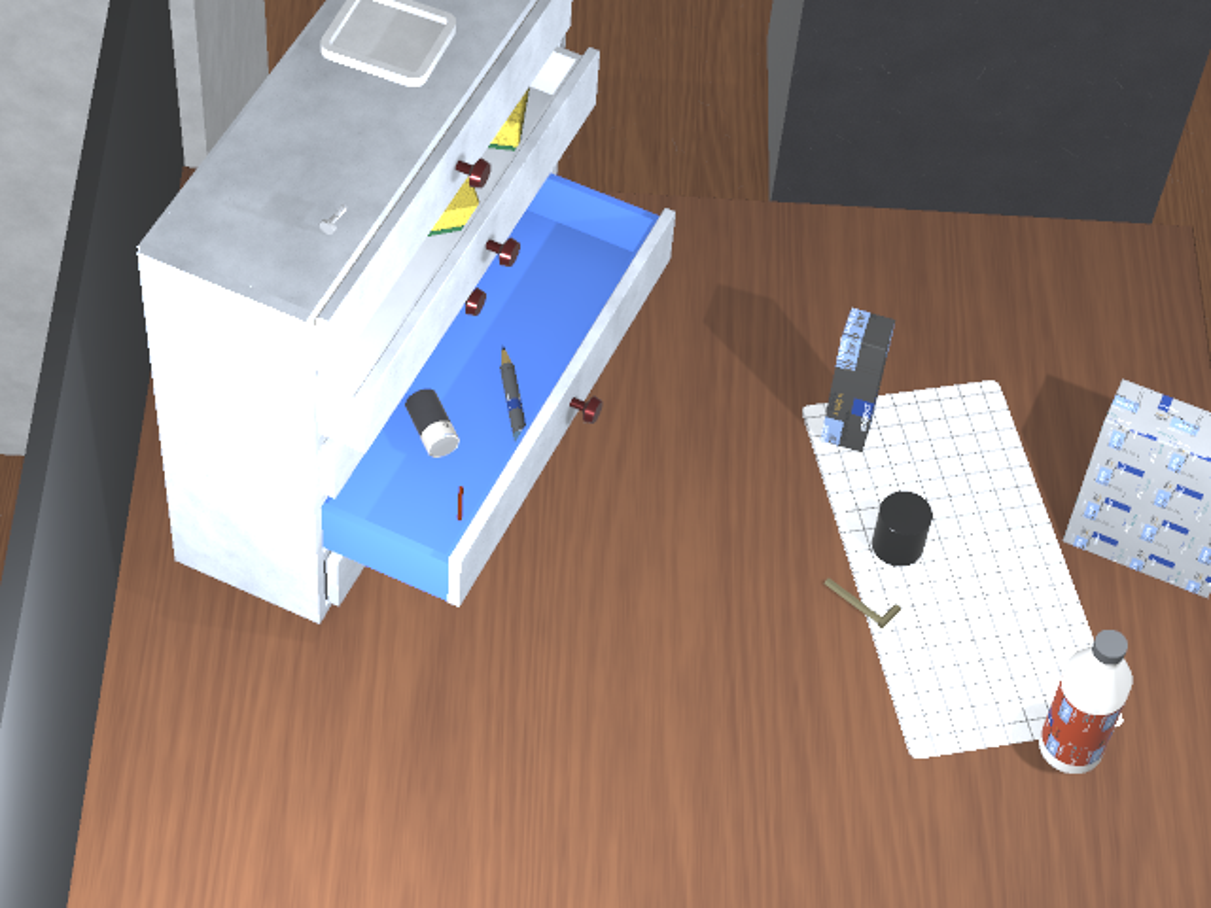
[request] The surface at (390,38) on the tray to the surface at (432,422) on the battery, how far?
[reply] Straight line: 0.38 metres.
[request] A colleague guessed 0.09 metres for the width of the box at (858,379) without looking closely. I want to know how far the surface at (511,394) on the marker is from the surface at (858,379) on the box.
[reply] It's about 0.35 metres.
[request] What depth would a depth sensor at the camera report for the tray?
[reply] 2.47 metres.
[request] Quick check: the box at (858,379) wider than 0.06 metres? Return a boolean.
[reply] False
